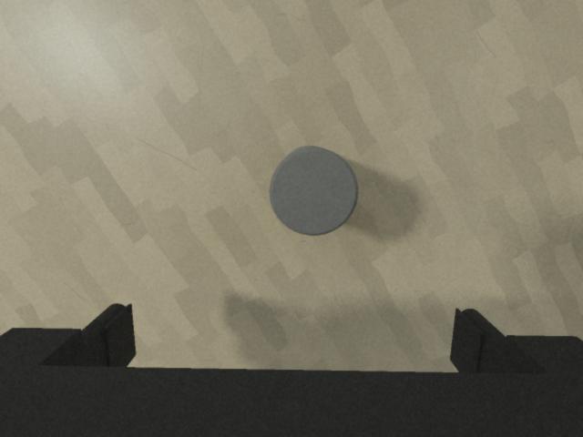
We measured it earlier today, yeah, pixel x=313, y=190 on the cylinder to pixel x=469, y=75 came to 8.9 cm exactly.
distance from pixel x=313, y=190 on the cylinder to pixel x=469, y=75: 8.9 cm
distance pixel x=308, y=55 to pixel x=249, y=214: 6.9 cm
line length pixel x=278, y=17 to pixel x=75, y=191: 11.2 cm
